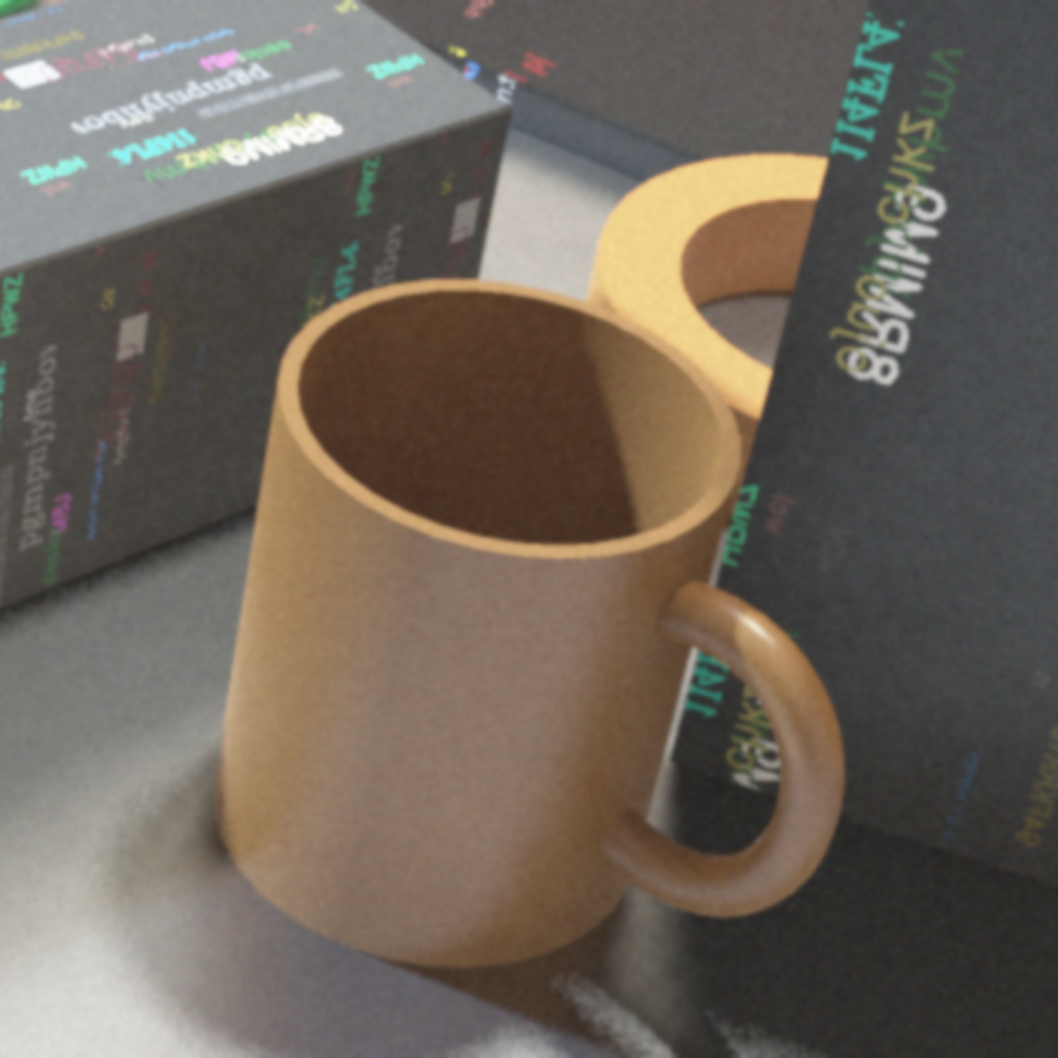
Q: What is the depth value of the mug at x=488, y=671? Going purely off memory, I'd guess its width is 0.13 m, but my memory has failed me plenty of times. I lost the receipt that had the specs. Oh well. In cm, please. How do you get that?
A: Real span ~ 9.6 cm
Edge pixels: (245, 588), (817, 680)
Span in pixels = sqrt((817 - 245)**2 + (680 - 588)**2) = 579 px
Focal length ~ 3440 px
Depth = focal length * real span / span in pixels = 3440 * 9.6 / 579 = 57.0 cm
